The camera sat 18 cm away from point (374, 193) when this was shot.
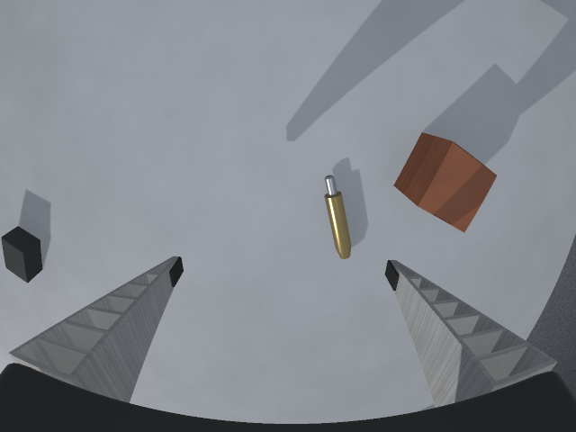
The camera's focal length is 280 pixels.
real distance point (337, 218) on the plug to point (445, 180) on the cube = 7 cm
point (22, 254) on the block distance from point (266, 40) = 26 cm
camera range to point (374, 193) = 18 cm
